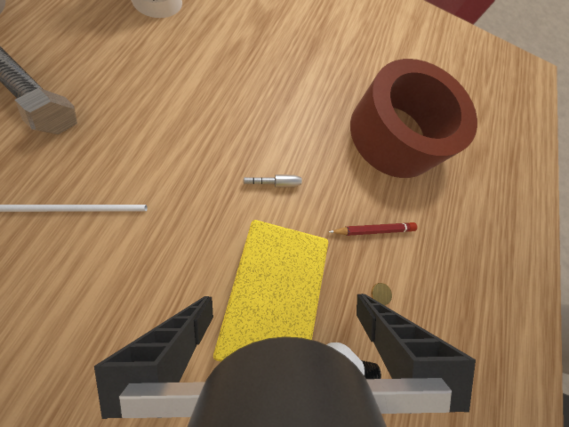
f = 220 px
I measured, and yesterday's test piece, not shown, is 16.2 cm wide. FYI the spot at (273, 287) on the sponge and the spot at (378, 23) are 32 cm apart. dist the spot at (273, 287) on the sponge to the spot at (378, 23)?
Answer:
32 cm.
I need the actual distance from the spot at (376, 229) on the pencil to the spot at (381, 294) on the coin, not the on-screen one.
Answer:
5.1 cm.
